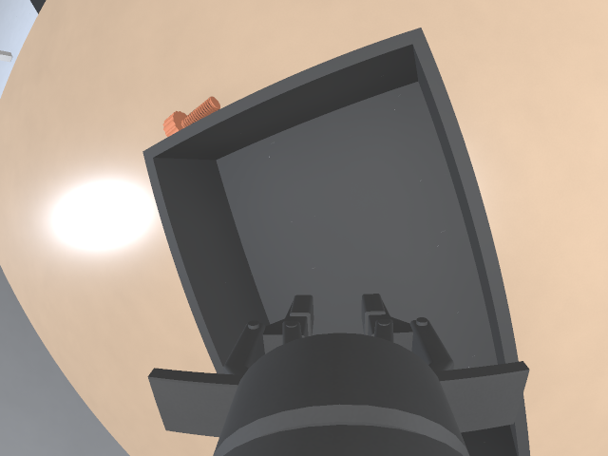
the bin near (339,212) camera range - 20 cm.
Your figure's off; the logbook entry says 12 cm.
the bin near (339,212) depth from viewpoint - 12 cm.
